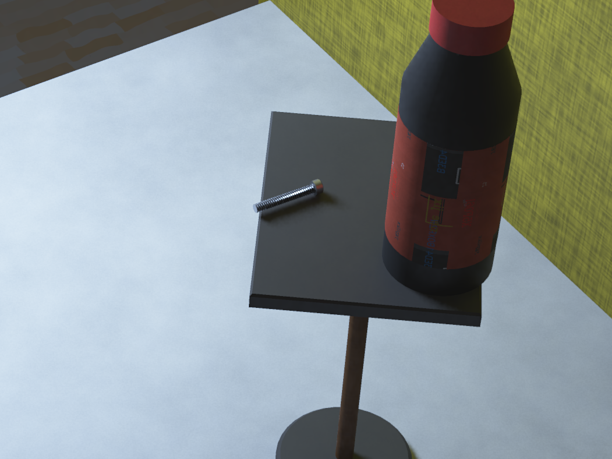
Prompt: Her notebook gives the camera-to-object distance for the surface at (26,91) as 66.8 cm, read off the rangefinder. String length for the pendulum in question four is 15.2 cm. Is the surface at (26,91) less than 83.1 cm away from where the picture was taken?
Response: yes

